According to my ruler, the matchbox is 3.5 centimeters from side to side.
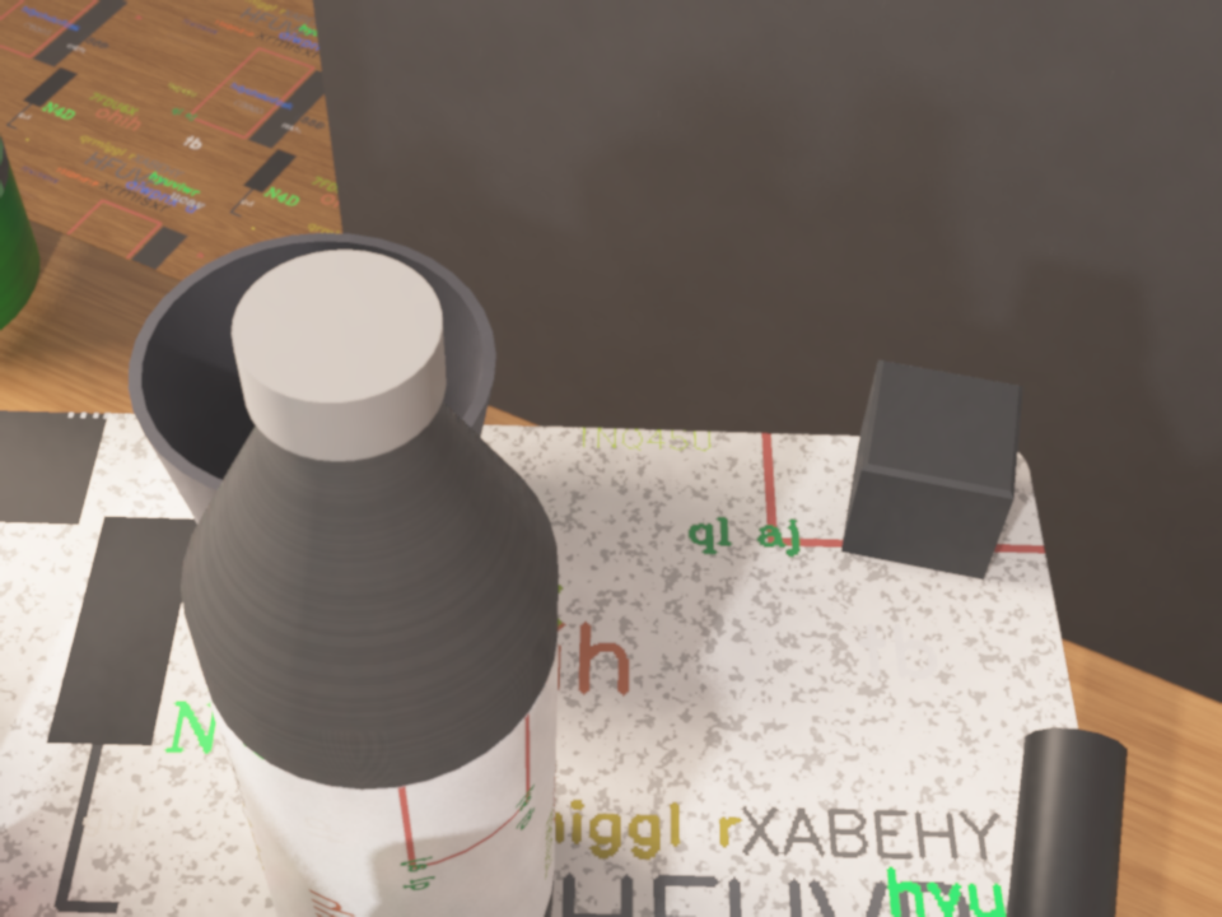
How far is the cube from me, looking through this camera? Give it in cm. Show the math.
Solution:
True size ≈ 4.2 cm
Edges: (855, 456), (1014, 485)
Apparent size = √((1014 − 855)² + (485 − 456)²) = 162 px
Focal length ≈ 1630 px
Distance from the camera = focal length × true size ÷ apparent size = 1630 × 4.2 ÷ 162 = 42.3 cm
